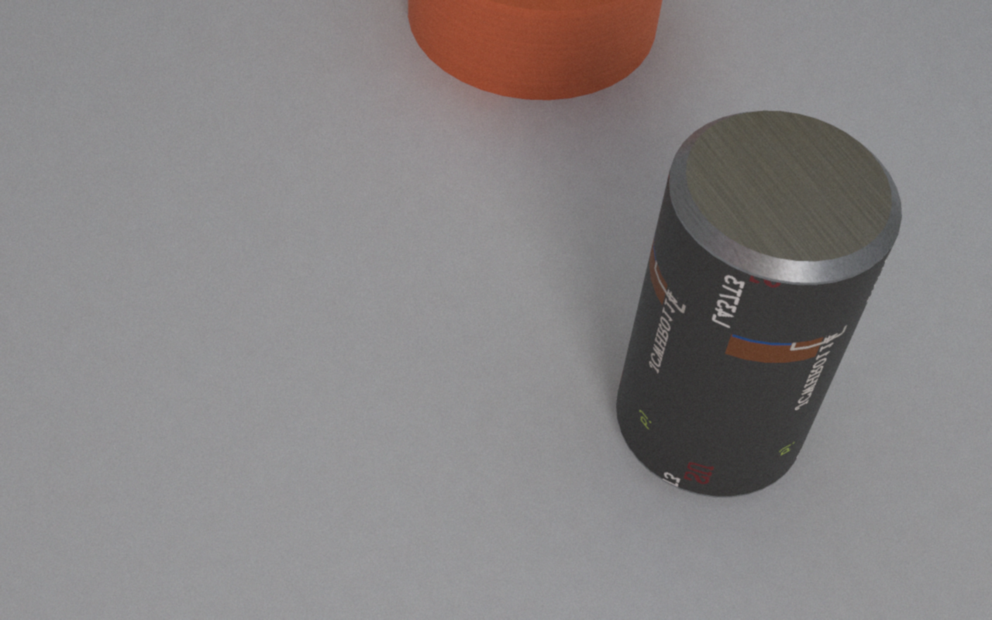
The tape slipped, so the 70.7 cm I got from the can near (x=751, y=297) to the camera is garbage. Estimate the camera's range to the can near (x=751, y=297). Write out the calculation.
Physical size: about 6.4 cm
Endpoints: (648, 258), (846, 347)
Size in the image = sqrt((846 - 648)^2 + (347 - 258)^2) = 217 px
Focal length: about 1330 px
Depth = focal length * physical size / size in the image = 1330 * 6.4 / 217 = 39.2 cm
